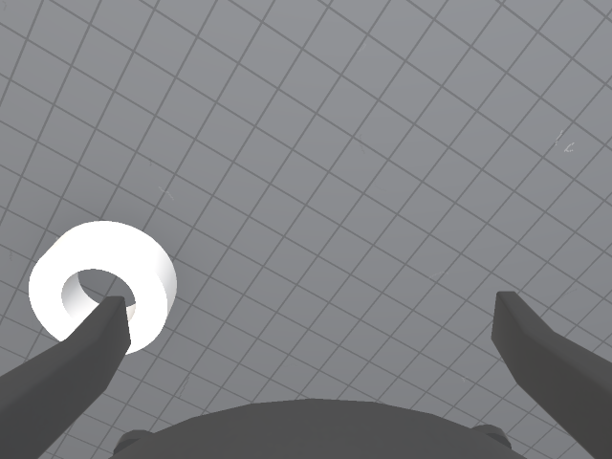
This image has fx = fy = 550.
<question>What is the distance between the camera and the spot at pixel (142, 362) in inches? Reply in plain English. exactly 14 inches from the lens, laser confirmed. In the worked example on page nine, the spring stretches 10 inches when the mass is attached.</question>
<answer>I'll go with the given 14 inches.</answer>
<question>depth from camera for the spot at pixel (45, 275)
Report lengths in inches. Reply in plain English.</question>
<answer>Depth: 12 inches.</answer>
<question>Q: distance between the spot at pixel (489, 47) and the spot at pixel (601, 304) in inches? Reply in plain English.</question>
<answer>Straight line: 7 inches.</answer>
